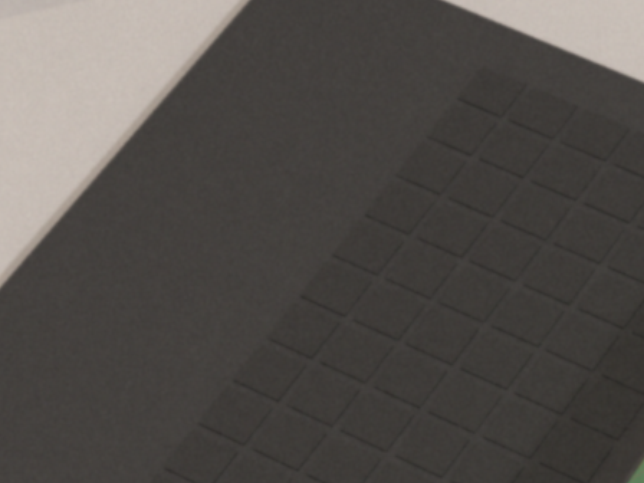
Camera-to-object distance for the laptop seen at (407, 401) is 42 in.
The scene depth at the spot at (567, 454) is 41.4 in.
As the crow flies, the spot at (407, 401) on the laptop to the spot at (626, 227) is 3.8 in.
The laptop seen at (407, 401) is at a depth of 42 in.
